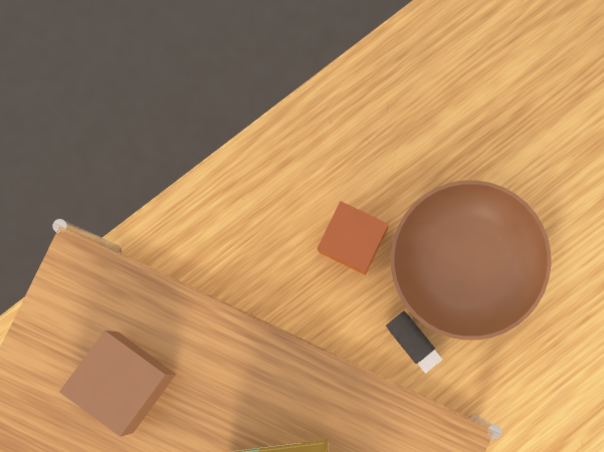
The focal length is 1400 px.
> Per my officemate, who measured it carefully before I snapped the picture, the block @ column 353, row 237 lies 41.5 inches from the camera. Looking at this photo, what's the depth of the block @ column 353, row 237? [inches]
41.5
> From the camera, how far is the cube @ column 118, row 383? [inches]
33.6
